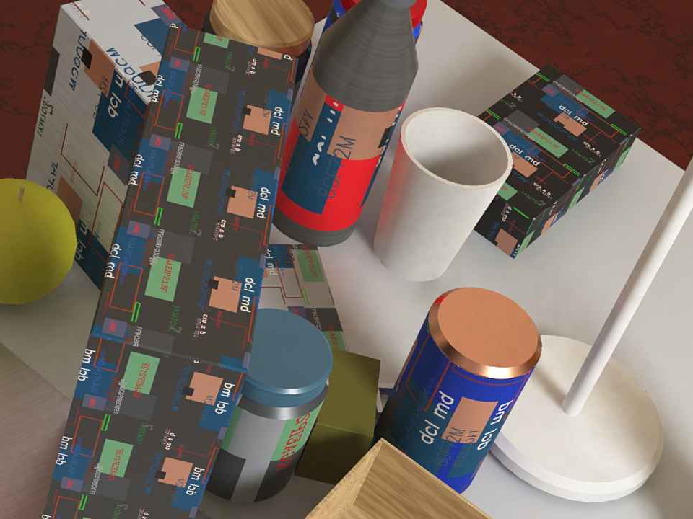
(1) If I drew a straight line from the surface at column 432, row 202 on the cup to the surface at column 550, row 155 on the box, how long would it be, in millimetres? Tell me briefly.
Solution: roughly 162mm
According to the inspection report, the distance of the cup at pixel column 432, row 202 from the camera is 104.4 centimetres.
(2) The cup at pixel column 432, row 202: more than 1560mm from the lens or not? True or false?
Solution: False.
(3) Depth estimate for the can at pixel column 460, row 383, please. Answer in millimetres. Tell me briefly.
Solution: The depth is 902mm.
